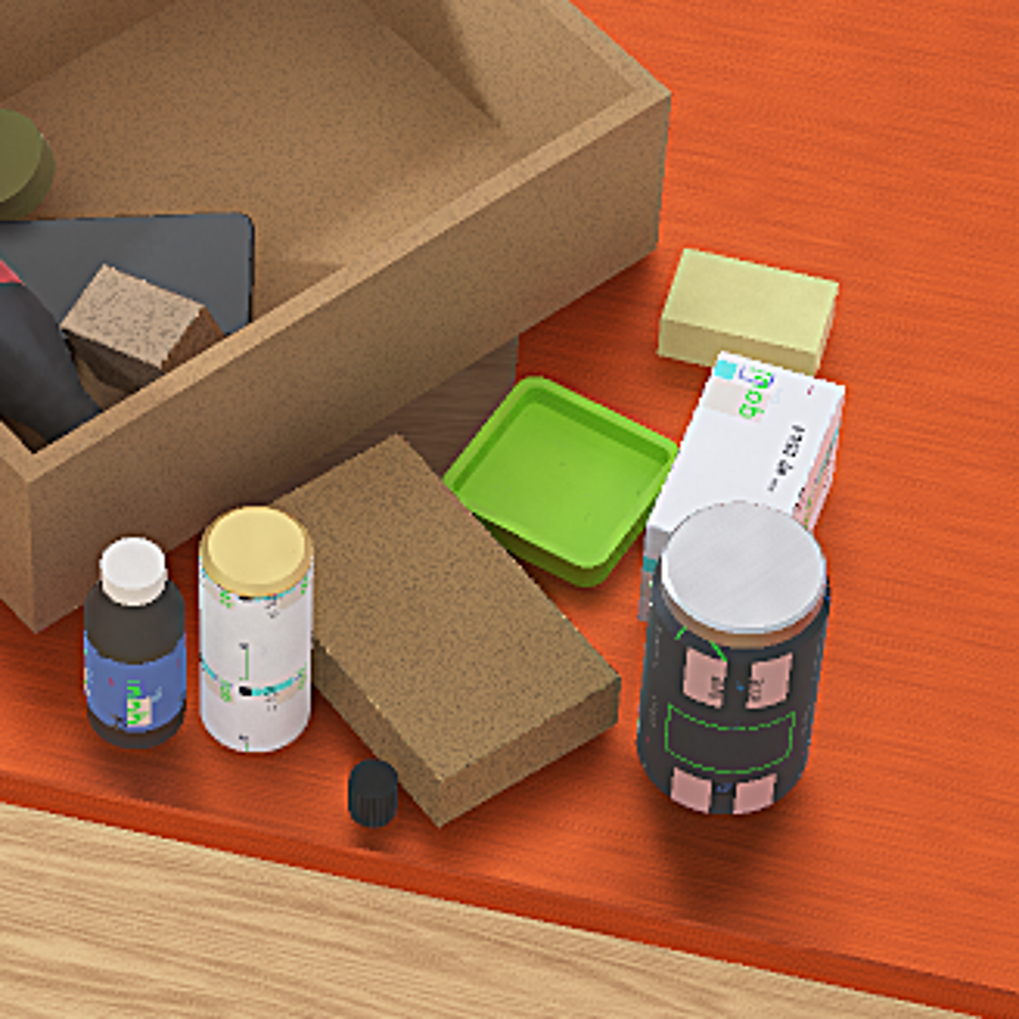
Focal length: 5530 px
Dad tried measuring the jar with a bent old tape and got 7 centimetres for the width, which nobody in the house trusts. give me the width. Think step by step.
Distance ≈ 255.6 cm
Edges: (647, 648), (817, 667)
Apparent span = √((817 − 647)² + (667 − 648)²) = 171 px
Physical span = distance × apparent span / focal length = 255.6 × 171 / 5530 = 7.9 cm
